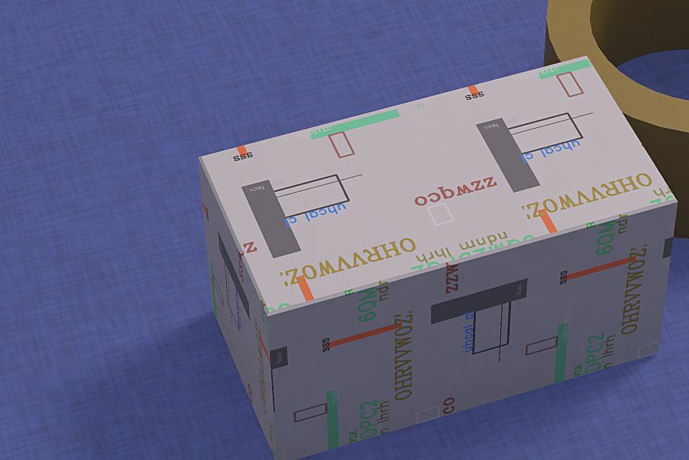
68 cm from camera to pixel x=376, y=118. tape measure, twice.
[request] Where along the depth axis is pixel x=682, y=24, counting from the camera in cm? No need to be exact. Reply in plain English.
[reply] 79 cm.
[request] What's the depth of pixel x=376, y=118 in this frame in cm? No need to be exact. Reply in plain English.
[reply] You said it's 68 cm.
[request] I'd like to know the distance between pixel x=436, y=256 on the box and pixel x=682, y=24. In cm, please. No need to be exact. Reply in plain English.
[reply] I get 19 cm.
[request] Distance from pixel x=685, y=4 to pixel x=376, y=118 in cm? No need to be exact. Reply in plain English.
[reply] It comes to 16 cm.
